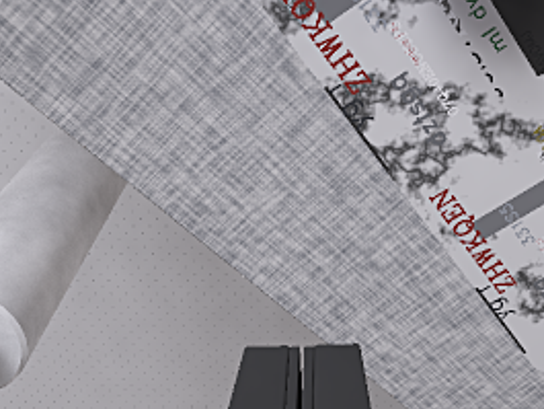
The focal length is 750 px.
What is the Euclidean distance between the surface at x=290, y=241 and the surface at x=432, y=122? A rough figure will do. 12 centimetres
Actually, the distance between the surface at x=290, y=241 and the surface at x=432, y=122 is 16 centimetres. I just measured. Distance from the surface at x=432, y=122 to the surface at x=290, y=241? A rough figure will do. 16 centimetres
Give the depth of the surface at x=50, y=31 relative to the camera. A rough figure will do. 58 centimetres
